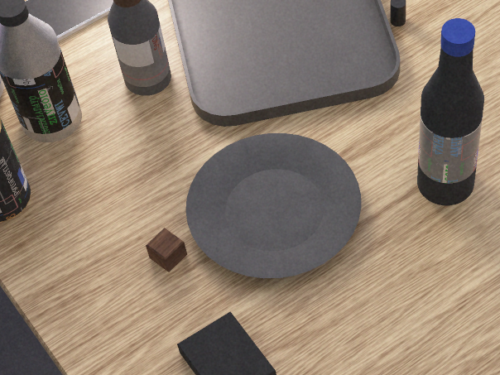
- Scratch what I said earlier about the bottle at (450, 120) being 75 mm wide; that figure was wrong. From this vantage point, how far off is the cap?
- Approx. 1350 mm
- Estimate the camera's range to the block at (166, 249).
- Approx. 1183 mm
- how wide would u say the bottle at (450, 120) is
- Approx. 58 mm
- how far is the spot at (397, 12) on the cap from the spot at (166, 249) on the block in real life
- Approx. 391 mm
